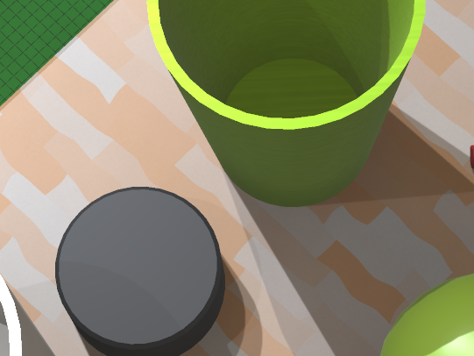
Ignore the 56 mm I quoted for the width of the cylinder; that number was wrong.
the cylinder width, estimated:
50 mm.
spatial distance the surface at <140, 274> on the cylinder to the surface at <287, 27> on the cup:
91 mm.
